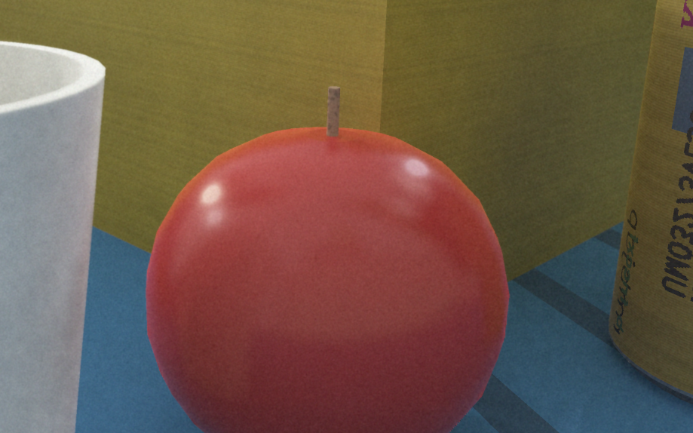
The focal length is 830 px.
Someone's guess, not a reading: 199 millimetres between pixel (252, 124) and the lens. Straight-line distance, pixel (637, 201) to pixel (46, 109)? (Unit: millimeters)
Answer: About 168 millimetres apart.
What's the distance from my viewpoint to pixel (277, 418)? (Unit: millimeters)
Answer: Approximately 153 millimetres.
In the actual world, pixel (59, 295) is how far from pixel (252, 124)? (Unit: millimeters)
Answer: roughly 134 millimetres
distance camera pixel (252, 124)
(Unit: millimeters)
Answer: Depth: 247 millimetres.
